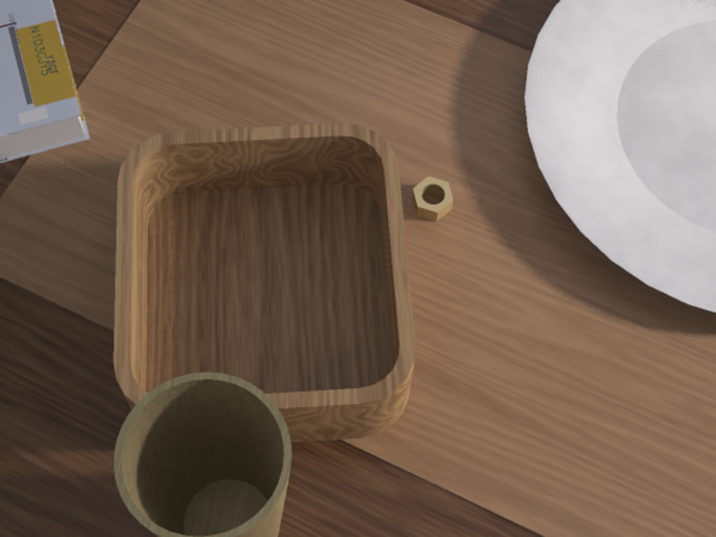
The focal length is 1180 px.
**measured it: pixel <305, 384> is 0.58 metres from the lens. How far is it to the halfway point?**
0.29 metres

